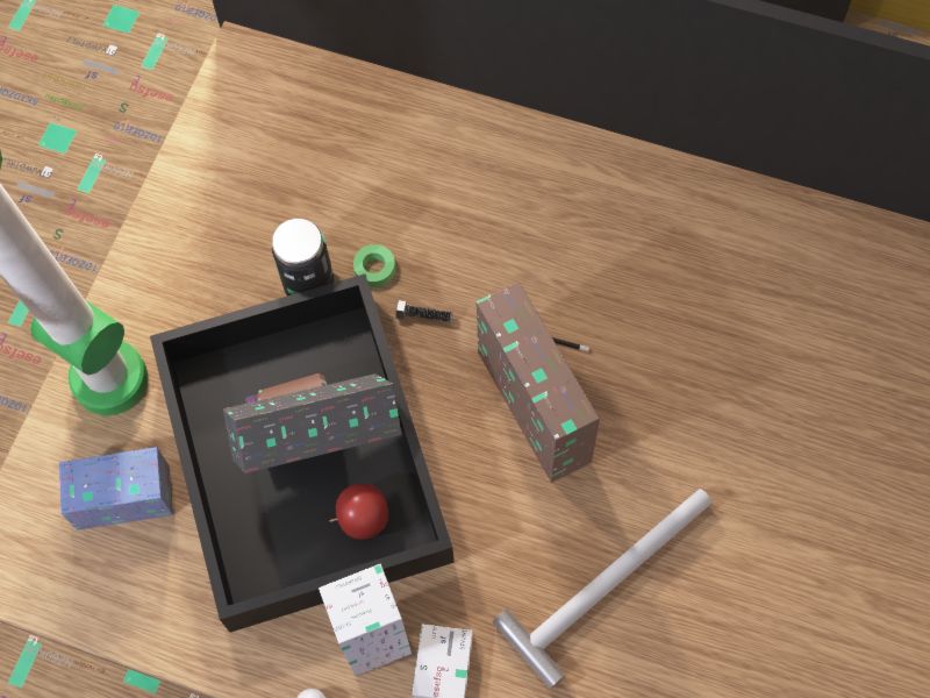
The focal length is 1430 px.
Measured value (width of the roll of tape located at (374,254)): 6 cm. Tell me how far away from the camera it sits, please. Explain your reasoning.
Physical size ≈ 6.0 cm (as stated)
Opposite edges: (353, 265), (394, 265)
Apparent size = 394 - 353 = 41 px
Distance = focal length × physical size / apparent size = 1430 × 6.0 / 41 = 209.3 cm
